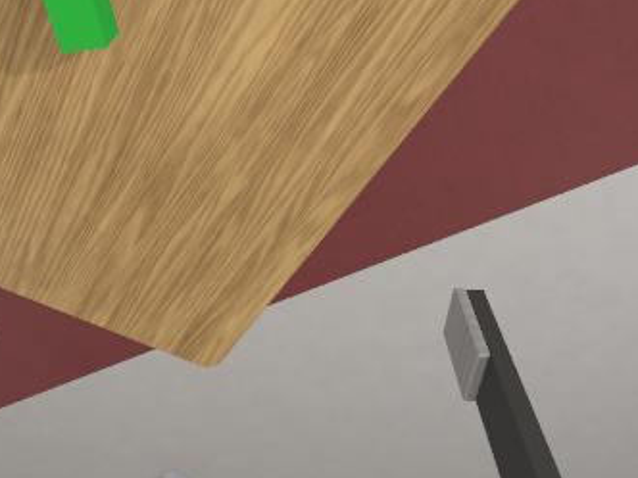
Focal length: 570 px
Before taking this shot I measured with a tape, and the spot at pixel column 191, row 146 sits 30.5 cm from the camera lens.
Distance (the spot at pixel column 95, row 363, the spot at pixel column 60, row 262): 9.4 cm
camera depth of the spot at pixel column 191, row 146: 30.5 cm
